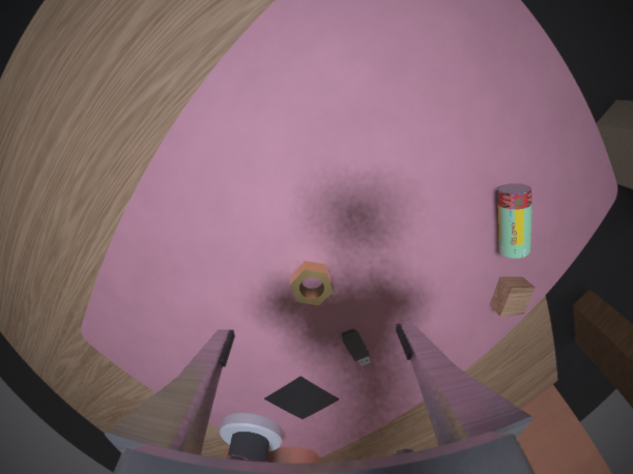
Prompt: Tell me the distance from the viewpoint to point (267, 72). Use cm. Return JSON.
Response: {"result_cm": 18.8}

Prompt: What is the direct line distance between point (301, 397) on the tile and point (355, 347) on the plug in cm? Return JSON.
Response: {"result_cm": 10.8}

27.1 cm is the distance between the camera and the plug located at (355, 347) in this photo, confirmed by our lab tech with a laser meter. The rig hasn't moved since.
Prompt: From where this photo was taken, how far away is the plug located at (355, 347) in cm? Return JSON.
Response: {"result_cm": 27.1}

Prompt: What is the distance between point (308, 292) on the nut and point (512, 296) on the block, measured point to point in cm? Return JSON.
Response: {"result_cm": 20.7}

